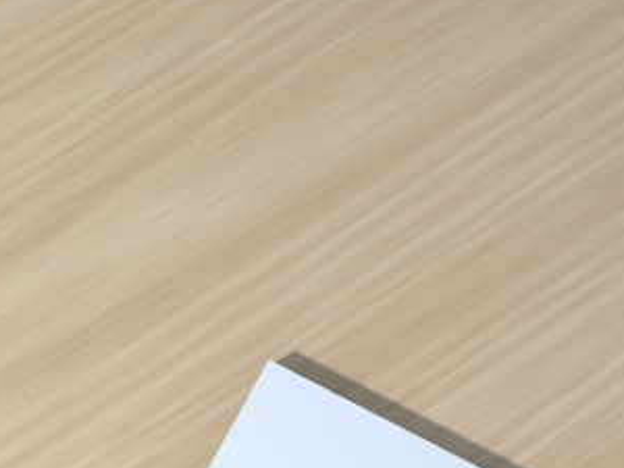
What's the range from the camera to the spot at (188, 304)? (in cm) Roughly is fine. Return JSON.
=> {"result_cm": 25}
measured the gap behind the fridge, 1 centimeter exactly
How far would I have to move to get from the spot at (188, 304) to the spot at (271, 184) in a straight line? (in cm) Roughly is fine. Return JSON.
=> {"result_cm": 4}
